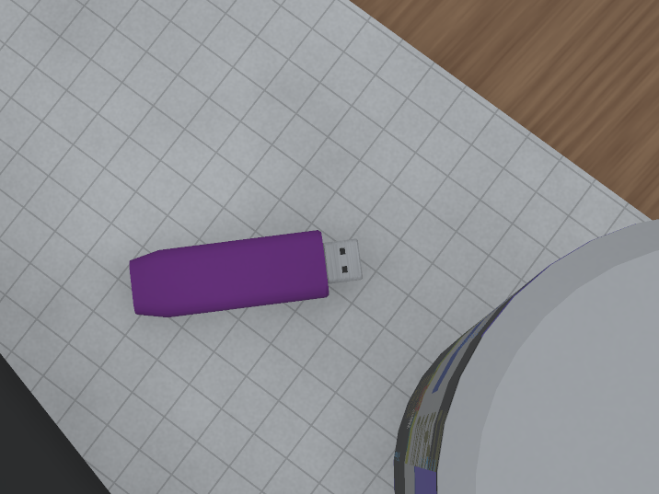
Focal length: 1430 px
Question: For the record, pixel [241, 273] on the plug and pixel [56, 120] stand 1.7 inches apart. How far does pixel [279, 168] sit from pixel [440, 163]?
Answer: roughly 1.1 inches

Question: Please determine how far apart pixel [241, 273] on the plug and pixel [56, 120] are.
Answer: 1.7 inches

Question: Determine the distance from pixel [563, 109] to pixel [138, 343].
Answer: roughly 3.3 inches

